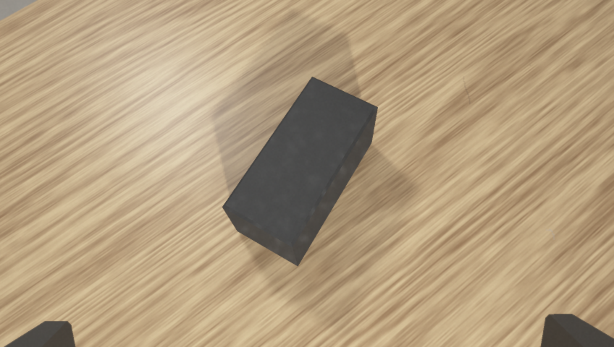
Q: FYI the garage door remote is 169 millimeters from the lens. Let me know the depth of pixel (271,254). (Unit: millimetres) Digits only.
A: 224
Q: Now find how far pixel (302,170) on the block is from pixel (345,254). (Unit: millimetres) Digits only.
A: 50
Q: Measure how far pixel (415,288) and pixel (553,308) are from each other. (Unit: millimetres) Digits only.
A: 60
